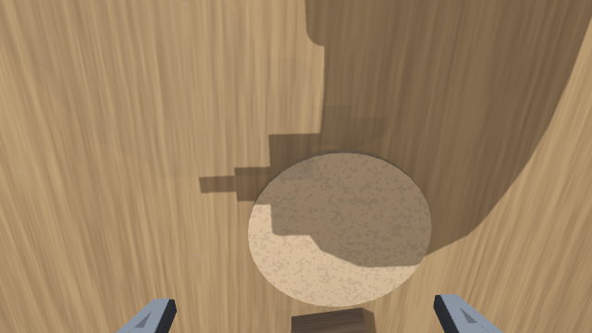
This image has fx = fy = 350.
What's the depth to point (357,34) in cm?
14.2 centimeters.
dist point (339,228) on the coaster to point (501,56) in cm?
10.3 centimeters.
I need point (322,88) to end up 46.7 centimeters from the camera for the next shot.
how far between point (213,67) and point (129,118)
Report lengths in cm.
4.5 centimeters.
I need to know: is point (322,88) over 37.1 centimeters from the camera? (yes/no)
No.
